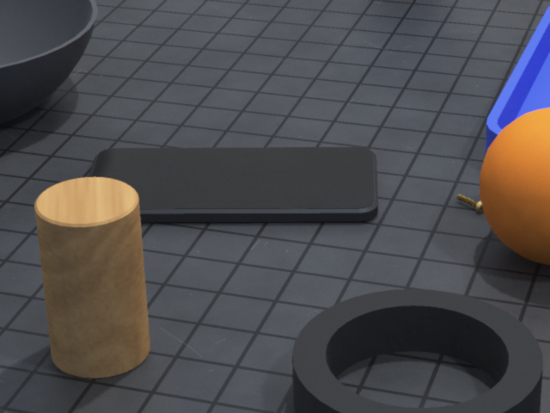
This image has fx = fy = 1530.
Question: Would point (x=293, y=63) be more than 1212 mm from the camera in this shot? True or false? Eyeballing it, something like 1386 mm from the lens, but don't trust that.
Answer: False.

